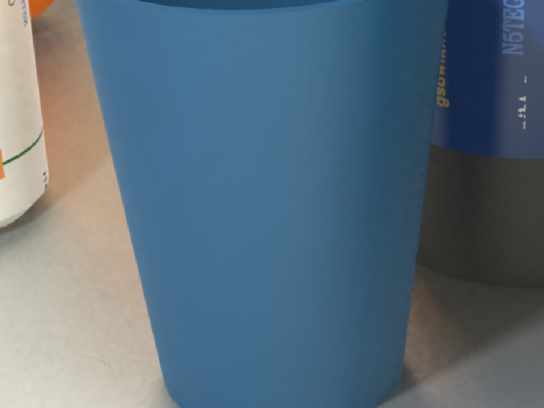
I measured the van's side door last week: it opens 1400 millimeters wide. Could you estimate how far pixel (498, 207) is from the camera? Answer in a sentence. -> The camera is 453 millimeters from pixel (498, 207).
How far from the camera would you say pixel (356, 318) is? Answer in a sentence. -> Pixel (356, 318) sits about 391 millimeters away.
